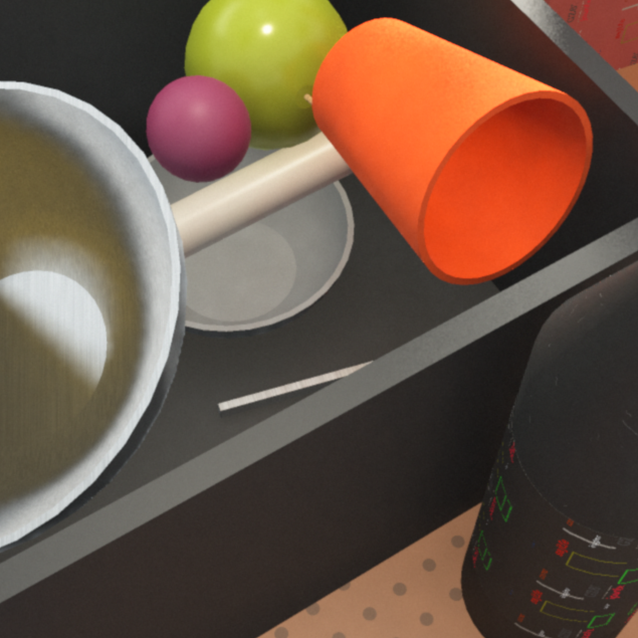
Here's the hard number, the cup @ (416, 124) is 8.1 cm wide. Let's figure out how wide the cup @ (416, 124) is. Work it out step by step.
Actual size ≈ 8.1 cm (given)
Answer: 8.1 cm
